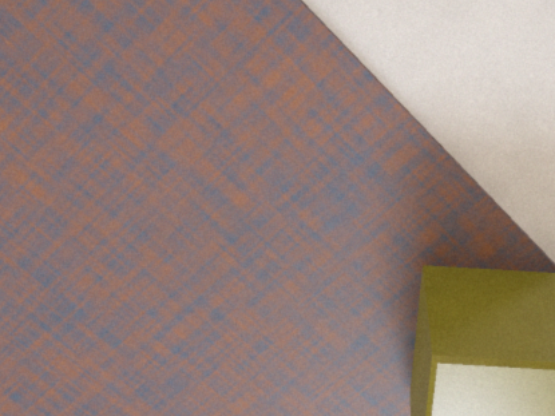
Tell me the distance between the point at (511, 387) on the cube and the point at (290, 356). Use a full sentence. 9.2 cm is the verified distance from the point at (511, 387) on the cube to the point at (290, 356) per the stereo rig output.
Measured in 3D, the distance from the point at (511, 387) on the cube to the point at (290, 356) is 9.2 cm.
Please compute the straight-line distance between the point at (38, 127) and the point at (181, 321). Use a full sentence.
In the real scene, the point at (38, 127) and the point at (181, 321) are separated by 8.2 cm, point to point.
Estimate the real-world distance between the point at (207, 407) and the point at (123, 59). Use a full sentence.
Measured in 3D, the distance from the point at (207, 407) to the point at (123, 59) is 13.2 cm.
